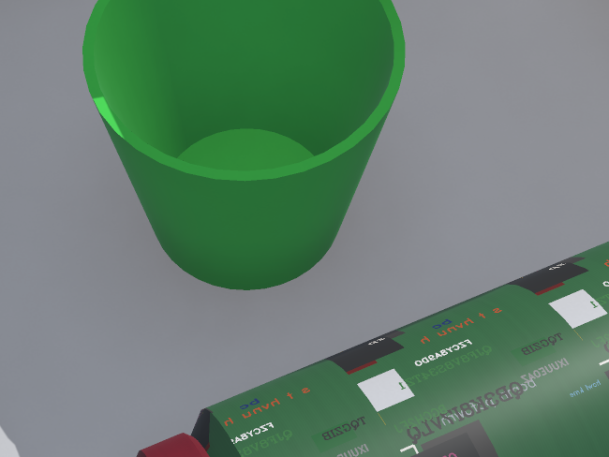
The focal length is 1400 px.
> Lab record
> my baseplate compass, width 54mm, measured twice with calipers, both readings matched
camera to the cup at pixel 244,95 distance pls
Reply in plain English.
Around 444mm.

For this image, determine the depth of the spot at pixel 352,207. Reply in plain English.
446mm.

